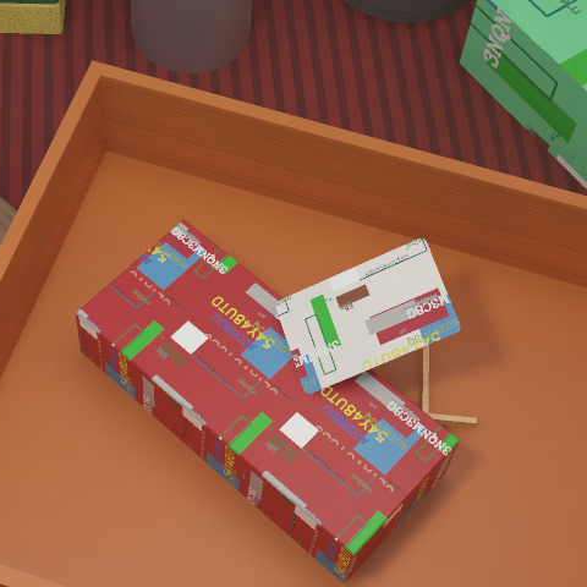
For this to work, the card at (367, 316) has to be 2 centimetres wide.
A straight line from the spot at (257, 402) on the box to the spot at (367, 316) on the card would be 7 centimetres long.
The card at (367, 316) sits 66 centimetres from the camera.
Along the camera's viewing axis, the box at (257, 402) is 66 centimetres out.
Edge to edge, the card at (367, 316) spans 5 centimetres.
